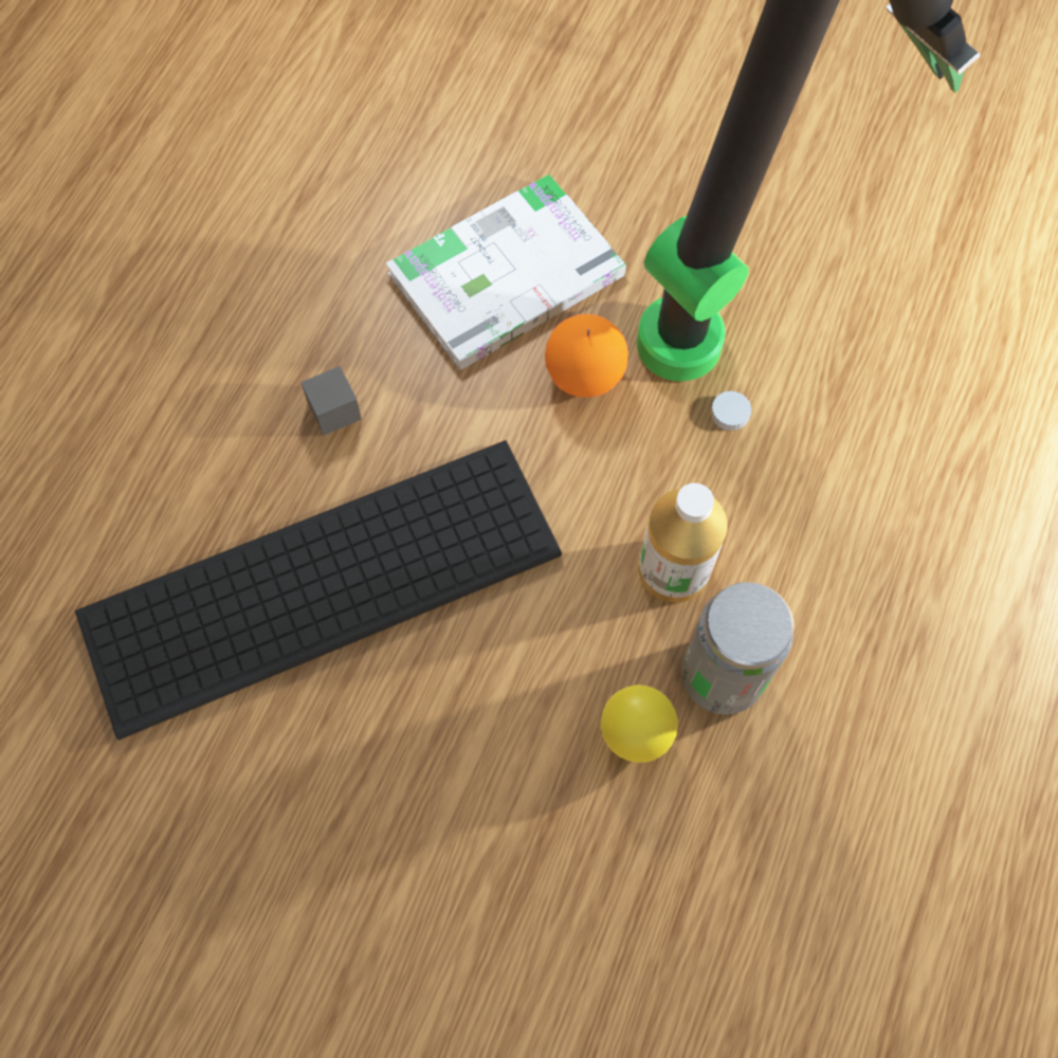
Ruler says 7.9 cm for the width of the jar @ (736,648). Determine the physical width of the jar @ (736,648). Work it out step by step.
Physical size ~ 7.9 cm (as stated)
No estimate is needed, so the answer is 7.9 cm.
